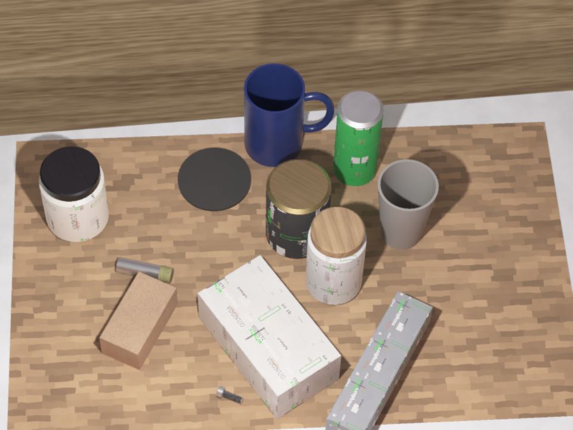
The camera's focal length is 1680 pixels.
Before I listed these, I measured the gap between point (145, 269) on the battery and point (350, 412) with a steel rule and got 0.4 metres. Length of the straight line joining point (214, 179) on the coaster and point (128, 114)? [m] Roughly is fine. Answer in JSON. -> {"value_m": 1.1}
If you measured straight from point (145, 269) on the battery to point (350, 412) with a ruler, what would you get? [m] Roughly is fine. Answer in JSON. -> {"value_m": 0.4}
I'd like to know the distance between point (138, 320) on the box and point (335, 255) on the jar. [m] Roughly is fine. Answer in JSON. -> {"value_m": 0.3}
